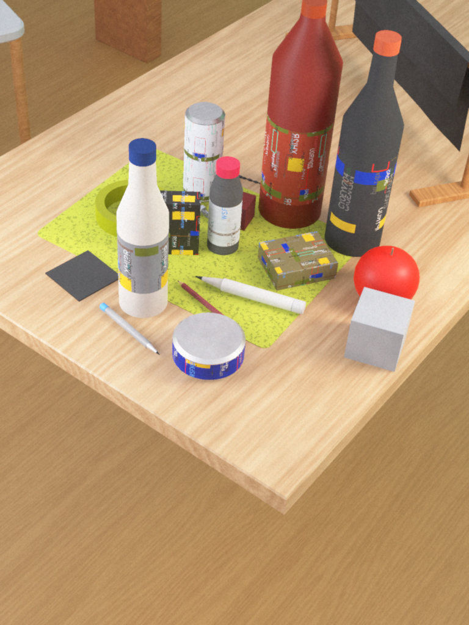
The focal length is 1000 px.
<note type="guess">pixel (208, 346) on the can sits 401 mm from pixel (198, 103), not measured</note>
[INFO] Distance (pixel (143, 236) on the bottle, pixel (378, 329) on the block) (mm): 289
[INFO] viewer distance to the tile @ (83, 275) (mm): 1275
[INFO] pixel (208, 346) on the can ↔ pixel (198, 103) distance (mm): 369
